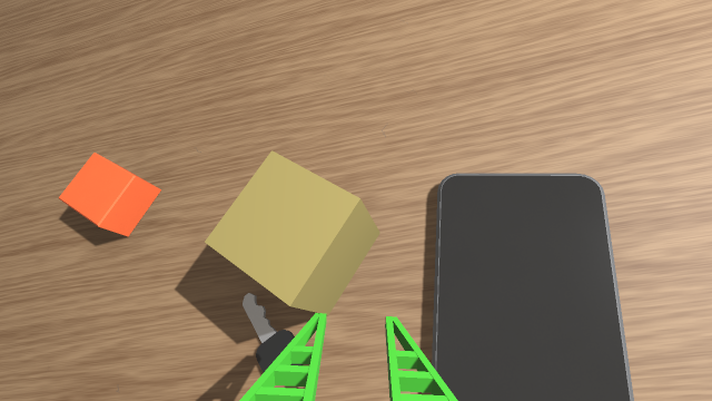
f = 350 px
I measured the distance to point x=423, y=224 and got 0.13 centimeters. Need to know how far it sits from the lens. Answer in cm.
About 17.7 centimeters, going by the photo. Is 0.13 centimeters a typo?
